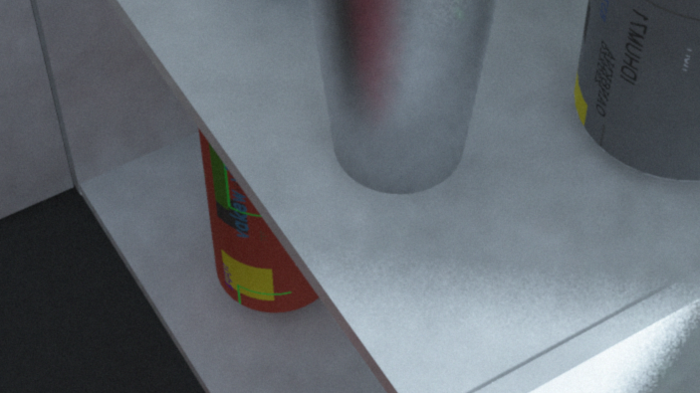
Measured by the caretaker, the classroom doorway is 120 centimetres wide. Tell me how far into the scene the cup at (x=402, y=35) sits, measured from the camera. Approximately 46.1 centimetres
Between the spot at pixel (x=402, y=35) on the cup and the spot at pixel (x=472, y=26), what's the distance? Approximately 2.3 centimetres
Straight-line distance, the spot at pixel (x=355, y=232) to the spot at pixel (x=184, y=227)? Approximately 30.8 centimetres
